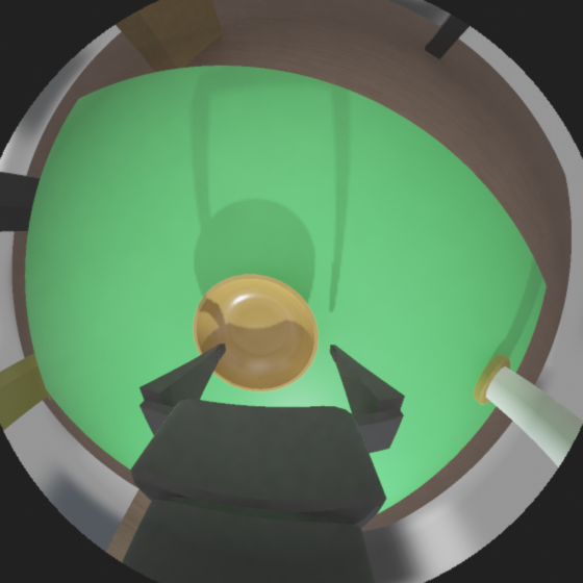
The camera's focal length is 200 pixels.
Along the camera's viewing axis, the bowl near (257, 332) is 16.9 cm out.
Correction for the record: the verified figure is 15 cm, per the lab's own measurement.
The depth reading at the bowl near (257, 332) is 15 cm.
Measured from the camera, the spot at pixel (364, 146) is 12.7 cm away.
